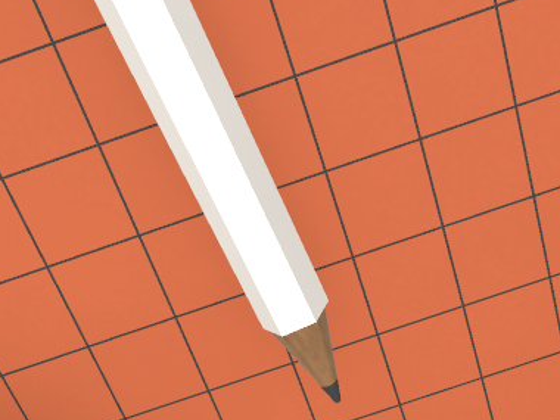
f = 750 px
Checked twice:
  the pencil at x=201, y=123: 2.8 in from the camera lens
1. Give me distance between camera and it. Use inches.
2.8 in
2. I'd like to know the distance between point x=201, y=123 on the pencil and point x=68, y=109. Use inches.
0.6 in
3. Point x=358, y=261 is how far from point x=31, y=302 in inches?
1.5 in
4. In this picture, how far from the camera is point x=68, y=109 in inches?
3 in
